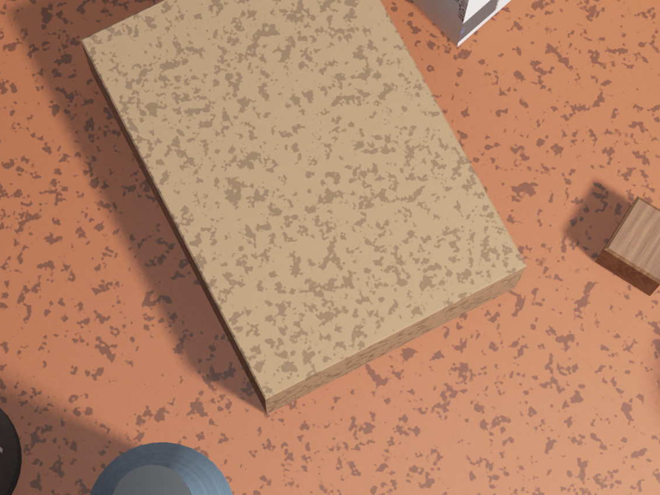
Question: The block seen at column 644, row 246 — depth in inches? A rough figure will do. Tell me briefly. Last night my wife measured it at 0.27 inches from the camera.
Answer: I think there's been a mix-up: it looks like 35 inches, not 0.27 inches.

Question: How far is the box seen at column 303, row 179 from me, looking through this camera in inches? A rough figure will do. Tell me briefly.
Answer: Maybe 35 inches.

